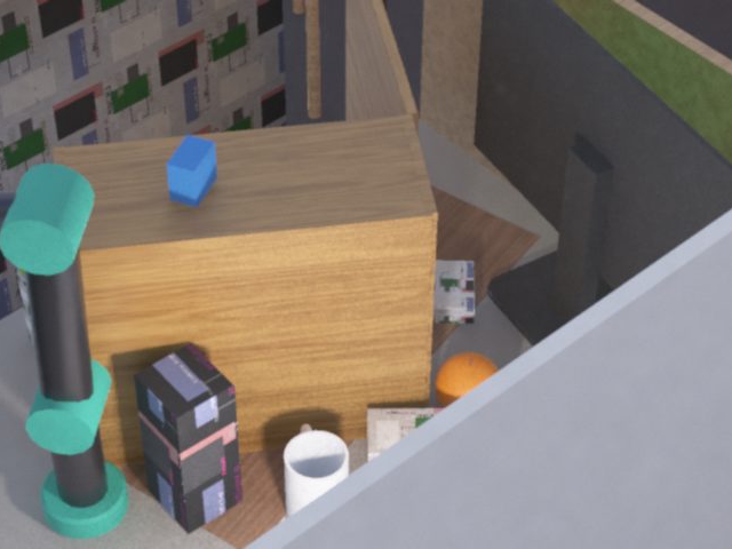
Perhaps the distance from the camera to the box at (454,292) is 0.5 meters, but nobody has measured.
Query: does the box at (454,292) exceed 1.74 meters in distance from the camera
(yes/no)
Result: yes
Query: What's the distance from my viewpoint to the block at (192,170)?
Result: 1.92 meters
